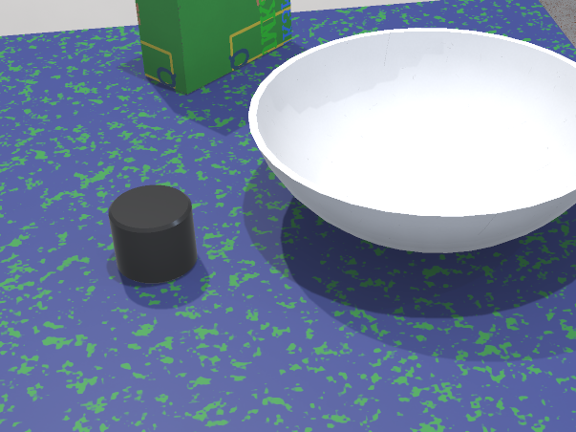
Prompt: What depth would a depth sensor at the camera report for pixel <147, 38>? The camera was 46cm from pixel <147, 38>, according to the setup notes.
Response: Based on your figure, 46cm.

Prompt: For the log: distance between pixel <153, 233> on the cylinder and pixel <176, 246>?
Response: Straight line: 1cm.

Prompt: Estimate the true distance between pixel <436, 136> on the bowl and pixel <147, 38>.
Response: It comes to 13cm.

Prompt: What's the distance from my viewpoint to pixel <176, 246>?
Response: It's 35cm away.

